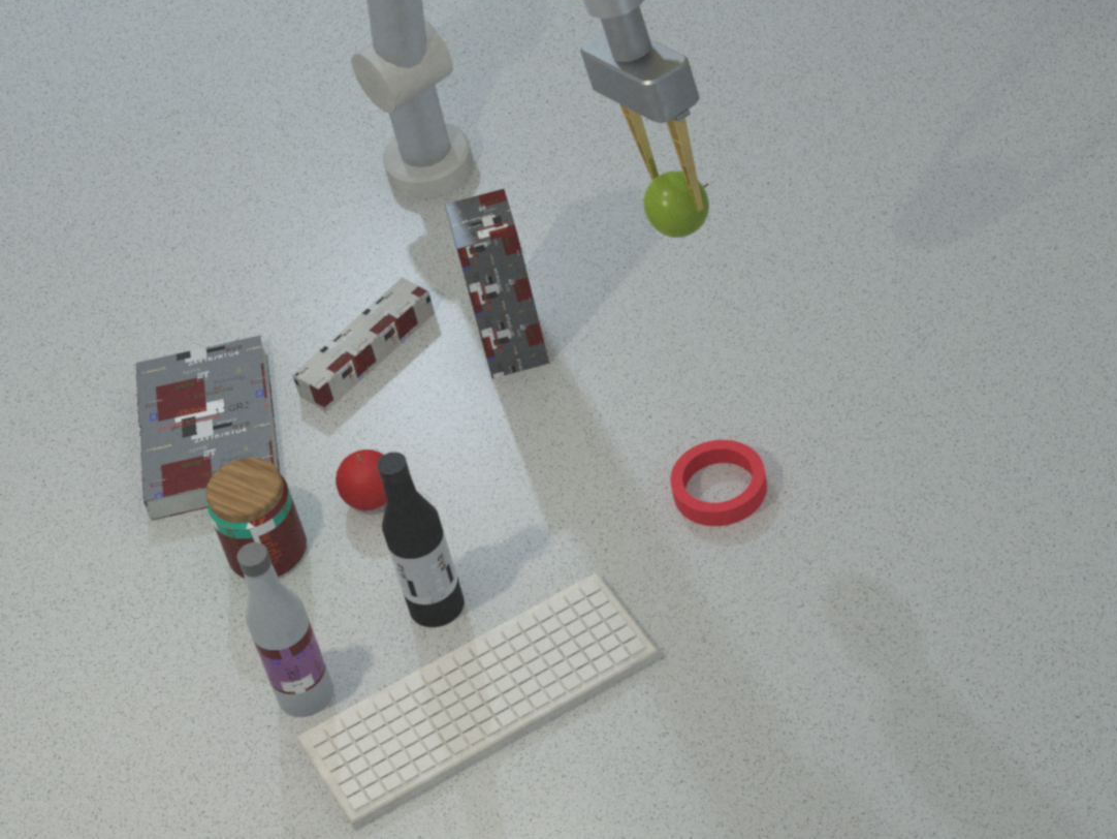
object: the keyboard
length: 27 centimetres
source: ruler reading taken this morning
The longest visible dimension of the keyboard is 27 centimetres.
